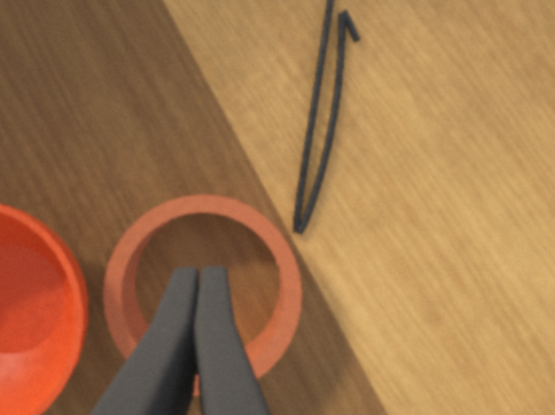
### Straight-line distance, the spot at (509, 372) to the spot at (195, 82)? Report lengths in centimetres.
Roughly 22.2 centimeters in a straight line.

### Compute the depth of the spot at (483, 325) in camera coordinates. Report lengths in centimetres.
Looks like 22.9 centimeters.

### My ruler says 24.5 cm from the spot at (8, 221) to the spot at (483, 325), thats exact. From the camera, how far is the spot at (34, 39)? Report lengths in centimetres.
The camera is 20.5 centimeters from the spot at (34, 39).

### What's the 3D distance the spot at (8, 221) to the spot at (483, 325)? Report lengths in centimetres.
You said it's 24.5 centimeters.

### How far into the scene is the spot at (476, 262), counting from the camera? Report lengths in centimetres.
22.8 centimeters from the camera.

